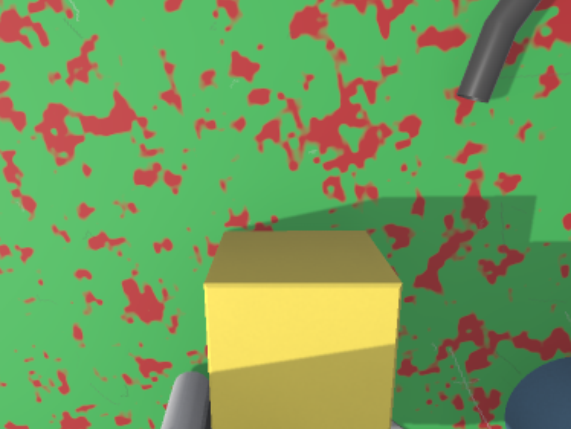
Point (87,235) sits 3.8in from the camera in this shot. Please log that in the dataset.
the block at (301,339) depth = 2.8in
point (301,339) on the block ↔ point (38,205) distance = 2.6in
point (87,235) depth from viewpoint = 3.8in
